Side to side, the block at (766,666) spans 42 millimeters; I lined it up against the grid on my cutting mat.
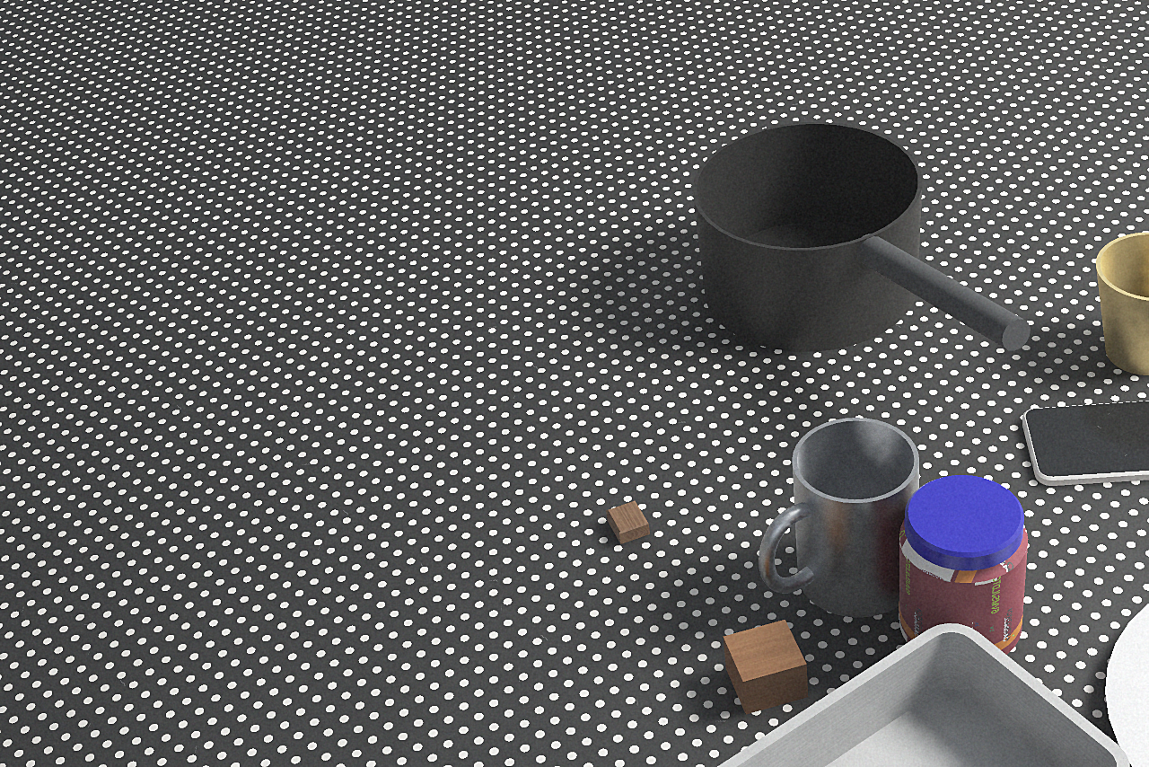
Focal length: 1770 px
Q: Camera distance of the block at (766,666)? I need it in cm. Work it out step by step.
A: Actual size = 4.2 cm, as given
Edge pixels: (730, 676), (802, 656)
Size in pixels = √((802 − 730)² + (676 − 656)²) = 75 px
Depth = focal length × actual size ÷ size in pixels = 1770 × 4.2 ÷ 75 = 99.1 cm
